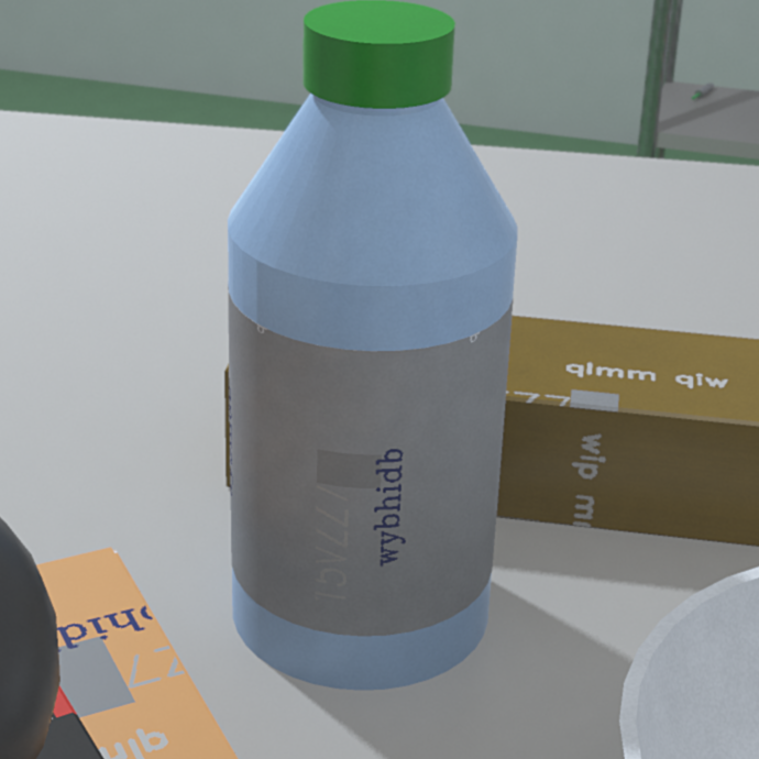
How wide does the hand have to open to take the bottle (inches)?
2.3 inches or so.
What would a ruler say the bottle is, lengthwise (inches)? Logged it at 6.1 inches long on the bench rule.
No need to estimate: it's 6.1 inches.
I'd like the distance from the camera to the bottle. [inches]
It's 13.1 inches away.
